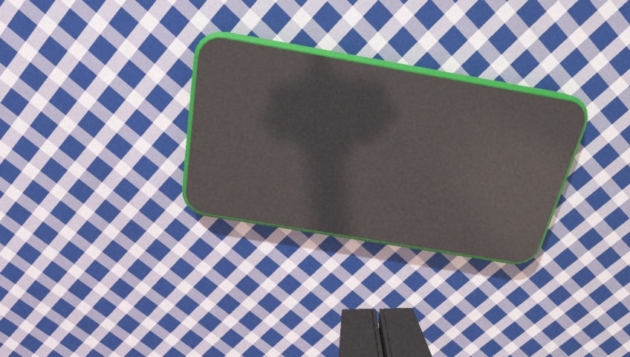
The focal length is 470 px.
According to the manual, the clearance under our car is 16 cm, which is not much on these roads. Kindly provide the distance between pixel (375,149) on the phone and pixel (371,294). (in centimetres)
Just about 7.4 centimeters.
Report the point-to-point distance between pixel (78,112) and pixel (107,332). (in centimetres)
It's about 10.7 centimeters.
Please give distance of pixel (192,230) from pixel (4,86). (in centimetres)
That's roughly 9.5 centimeters.
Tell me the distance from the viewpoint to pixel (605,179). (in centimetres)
It's about 20.5 centimeters away.
